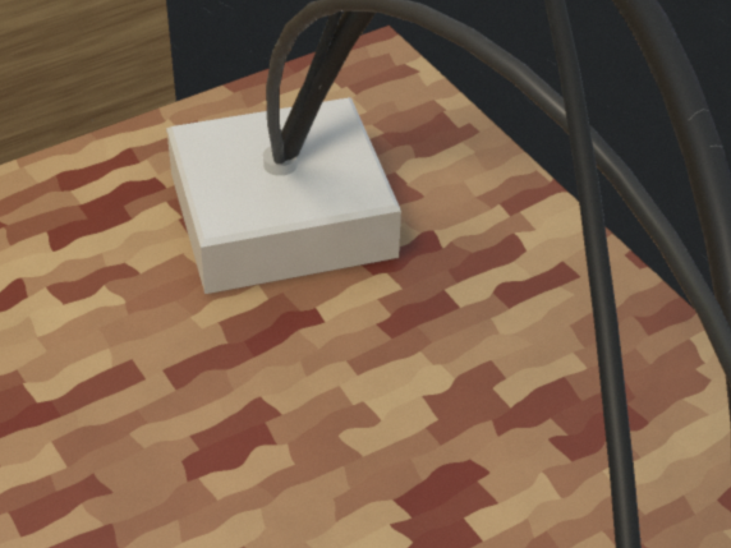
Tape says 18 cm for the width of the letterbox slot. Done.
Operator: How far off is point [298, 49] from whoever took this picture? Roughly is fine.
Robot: 208 cm
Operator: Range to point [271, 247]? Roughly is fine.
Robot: 53 cm
